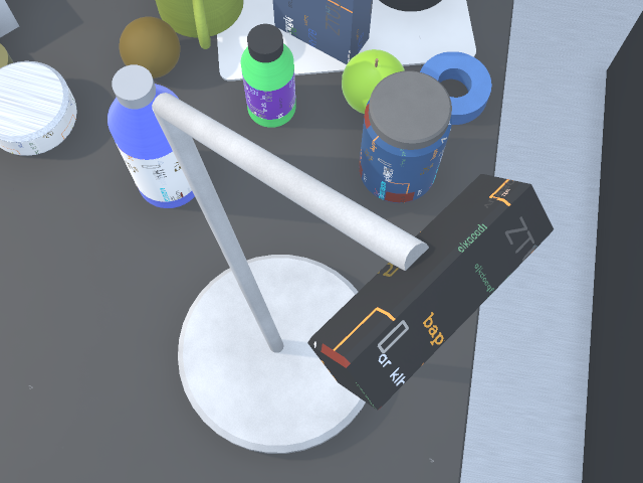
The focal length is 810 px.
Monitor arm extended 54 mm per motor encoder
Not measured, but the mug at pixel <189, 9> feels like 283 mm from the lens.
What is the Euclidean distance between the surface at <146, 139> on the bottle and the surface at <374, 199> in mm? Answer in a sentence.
The direct distance between the surface at <146, 139> on the bottle and the surface at <374, 199> works out to 222 mm.
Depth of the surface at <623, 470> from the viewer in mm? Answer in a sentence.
The range from the camera to the surface at <623, 470> is 1126 mm.
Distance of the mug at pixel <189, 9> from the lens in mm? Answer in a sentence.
The z-distance from the camera to the mug at pixel <189, 9> is 762 mm.
